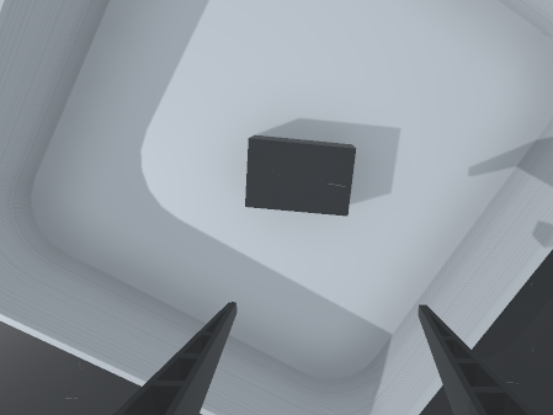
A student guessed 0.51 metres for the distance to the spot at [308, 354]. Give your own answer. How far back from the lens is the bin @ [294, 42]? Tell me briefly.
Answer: Estimated at 0.222 metres.
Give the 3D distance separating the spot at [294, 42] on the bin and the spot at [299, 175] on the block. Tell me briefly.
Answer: Just about 0.08 metres.
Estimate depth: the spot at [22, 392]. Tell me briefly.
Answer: Approximately 0.314 metres.
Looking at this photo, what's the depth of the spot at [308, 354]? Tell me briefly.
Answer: 0.279 metres from the camera.
